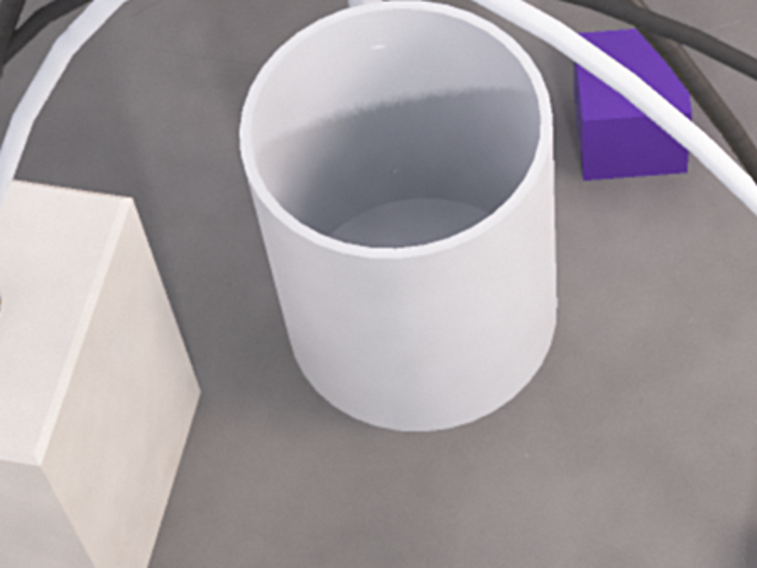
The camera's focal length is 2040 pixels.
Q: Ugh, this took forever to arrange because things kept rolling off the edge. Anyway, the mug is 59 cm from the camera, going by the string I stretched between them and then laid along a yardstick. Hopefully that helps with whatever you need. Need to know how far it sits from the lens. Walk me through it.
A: Distance ≈ 59.0 cm (given)
No estimate is needed, so the answer is 59.0 cm.
